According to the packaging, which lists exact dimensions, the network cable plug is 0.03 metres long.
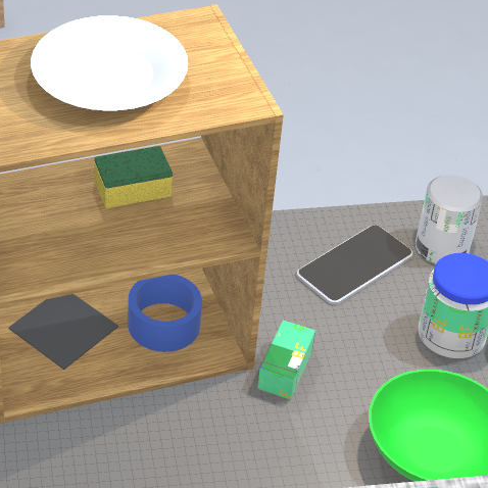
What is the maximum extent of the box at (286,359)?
Maybe 0.1 metres.
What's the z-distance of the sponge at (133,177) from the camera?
Looks like 1.7 metres.
